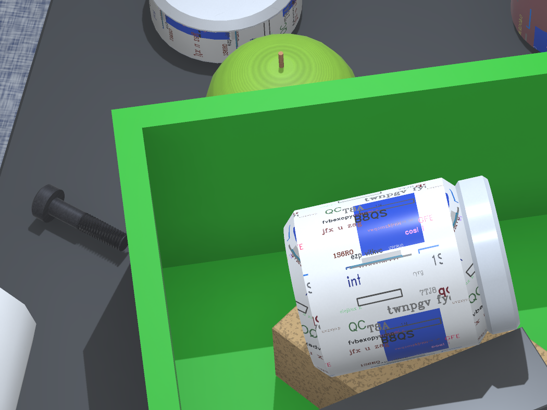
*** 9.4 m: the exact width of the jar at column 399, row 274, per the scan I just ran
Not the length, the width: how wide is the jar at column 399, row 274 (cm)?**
That 9.4 m doesn't fit this picture. I'd estimate 9.4 centimeters.

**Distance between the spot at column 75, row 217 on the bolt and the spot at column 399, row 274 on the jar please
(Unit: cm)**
It's about 24.2 centimeters.

